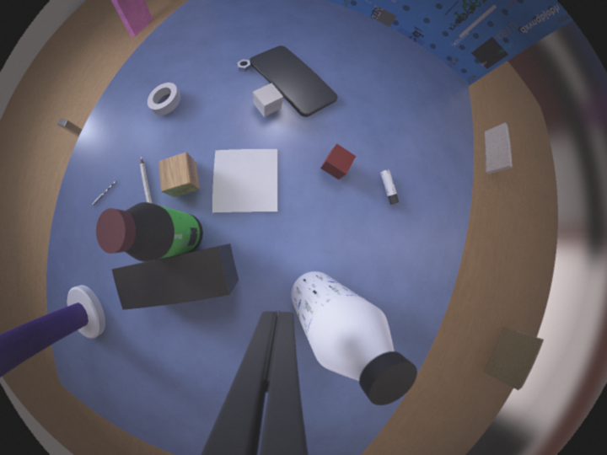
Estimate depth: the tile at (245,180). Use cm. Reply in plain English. Depth: 25.8 centimetres.
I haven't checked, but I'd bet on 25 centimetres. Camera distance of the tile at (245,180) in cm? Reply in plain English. It's 25.8 centimetres away.
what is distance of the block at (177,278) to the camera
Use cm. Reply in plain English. The camera is 17.8 centimetres from the block at (177,278).
